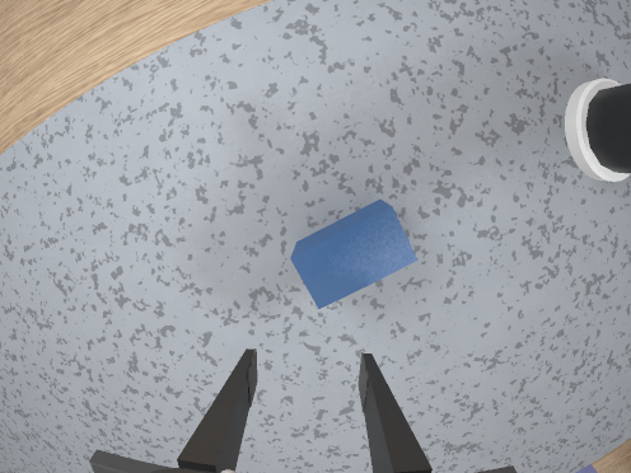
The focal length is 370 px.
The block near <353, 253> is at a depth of 0.223 m.
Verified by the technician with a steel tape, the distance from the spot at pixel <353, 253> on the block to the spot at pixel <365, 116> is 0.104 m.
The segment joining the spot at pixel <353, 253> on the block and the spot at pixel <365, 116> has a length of 0.104 m.
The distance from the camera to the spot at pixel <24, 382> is 0.319 m.
